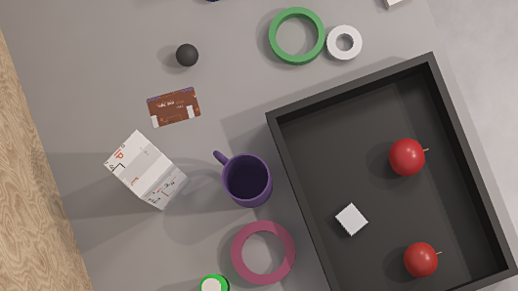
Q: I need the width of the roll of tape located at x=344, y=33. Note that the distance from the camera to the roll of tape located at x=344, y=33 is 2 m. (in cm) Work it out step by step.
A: Distance from the camera = 200.0 cm (given)
Opposite edges: (326, 43), (362, 43)
Span in the image = 362 − 326 = 36 px
Focal length ≈ 830 px
Physical span = distance from the camera × span in the image ÷ focal length = 200.0 × 36 ÷ 830 = 8.7 cm
